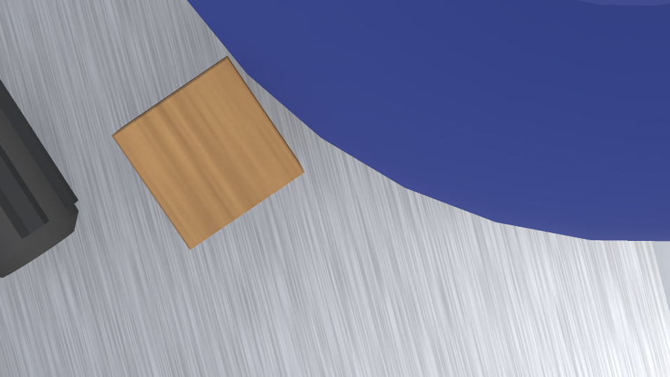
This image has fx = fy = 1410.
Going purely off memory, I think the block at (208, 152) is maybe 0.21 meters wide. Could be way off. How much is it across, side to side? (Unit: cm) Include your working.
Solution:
Depth ≈ 28.5 cm
Endpoints: (150, 192), (266, 113)
Apparent span = sqrt((266 - 150)^2 + (192 - 113)^2) = 140 px
Real span = depth * apparent span / focal length = 28.5 * 140 / 1410 = 2.8 cm
